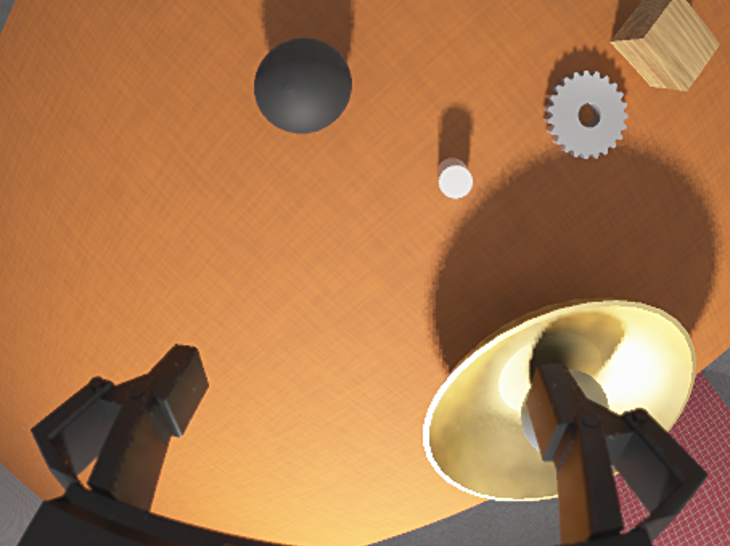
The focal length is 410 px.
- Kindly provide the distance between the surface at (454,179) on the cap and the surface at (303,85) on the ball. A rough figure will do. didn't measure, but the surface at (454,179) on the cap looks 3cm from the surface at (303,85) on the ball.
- 8cm
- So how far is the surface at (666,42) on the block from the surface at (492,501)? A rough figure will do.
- 171cm
